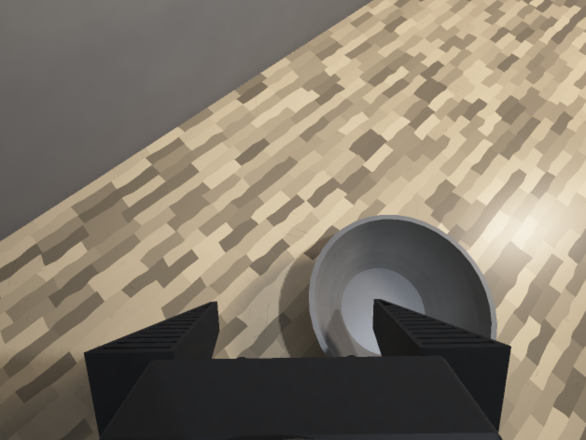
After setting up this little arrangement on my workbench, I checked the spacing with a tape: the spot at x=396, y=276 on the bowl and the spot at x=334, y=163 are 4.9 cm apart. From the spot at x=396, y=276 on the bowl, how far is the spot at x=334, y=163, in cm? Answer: 4.9 cm
